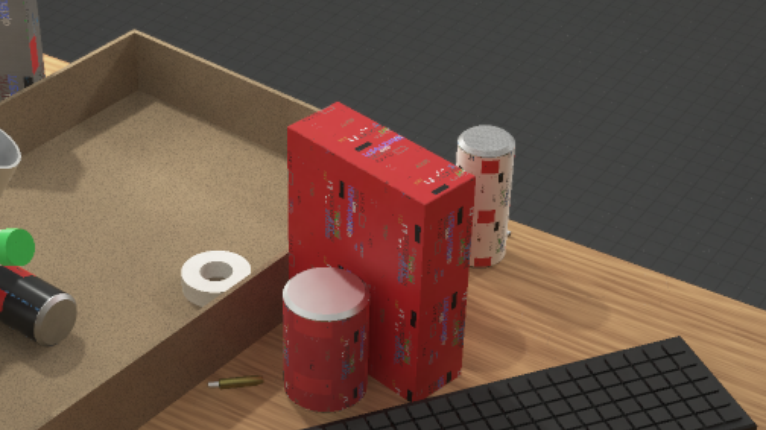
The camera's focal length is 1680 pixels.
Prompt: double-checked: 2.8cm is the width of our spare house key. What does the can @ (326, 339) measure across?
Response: Roughly 7cm.

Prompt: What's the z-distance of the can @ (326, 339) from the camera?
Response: Roughly 141cm.

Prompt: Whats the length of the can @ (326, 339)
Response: Roughly 13cm.

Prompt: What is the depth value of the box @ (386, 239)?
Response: Roughly 139cm.

